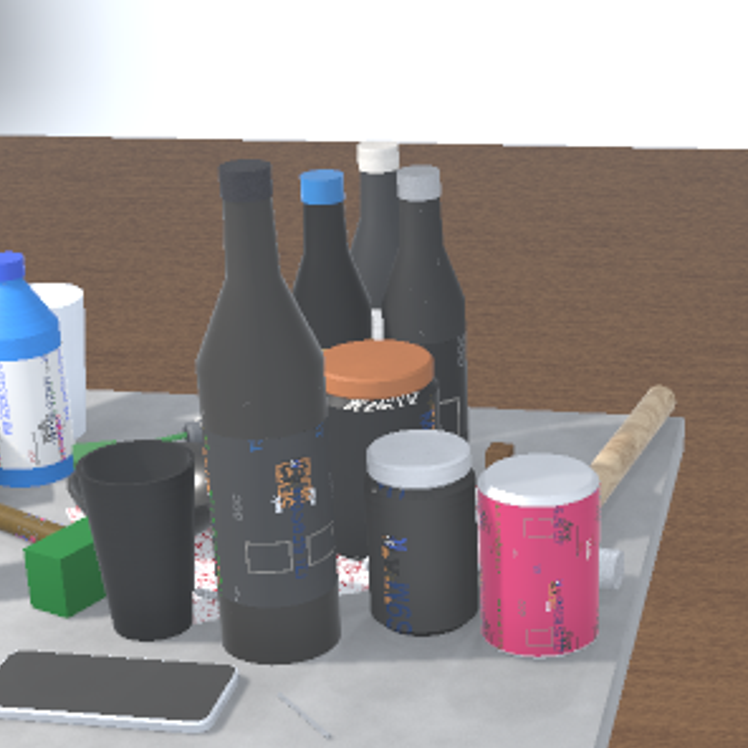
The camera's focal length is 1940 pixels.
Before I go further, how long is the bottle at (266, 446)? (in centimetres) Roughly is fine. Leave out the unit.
31
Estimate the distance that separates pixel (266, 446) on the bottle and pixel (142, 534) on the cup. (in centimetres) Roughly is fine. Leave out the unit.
11
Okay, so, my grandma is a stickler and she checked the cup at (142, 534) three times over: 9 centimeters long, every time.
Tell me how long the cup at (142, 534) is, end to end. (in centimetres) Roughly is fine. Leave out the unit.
9
